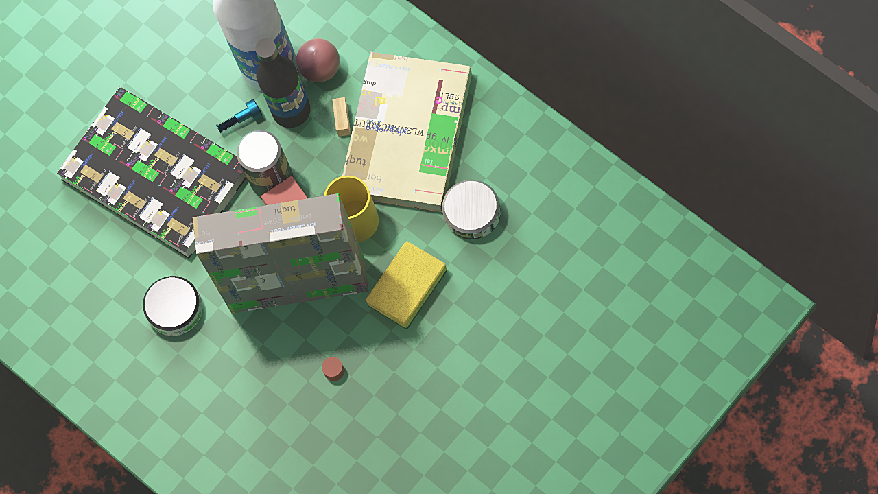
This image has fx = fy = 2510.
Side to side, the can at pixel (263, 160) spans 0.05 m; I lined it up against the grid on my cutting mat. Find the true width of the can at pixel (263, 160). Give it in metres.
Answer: 0.05
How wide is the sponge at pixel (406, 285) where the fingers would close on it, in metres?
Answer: 0.06
